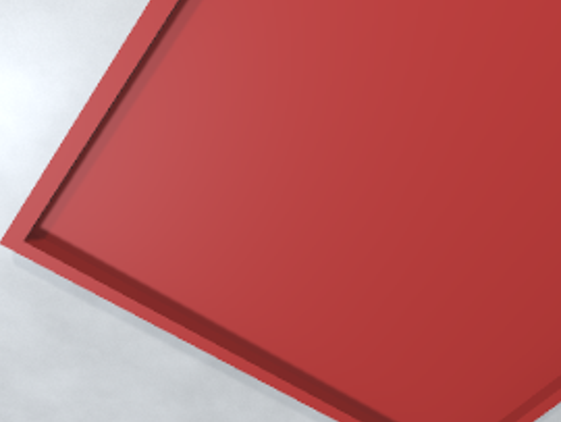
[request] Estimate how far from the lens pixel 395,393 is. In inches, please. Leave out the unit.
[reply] 13
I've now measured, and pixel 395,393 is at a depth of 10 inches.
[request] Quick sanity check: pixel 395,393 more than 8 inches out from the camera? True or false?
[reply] true
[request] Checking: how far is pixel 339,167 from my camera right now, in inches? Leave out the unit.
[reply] 8
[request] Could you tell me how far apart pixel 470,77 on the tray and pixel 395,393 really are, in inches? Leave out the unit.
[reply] 5
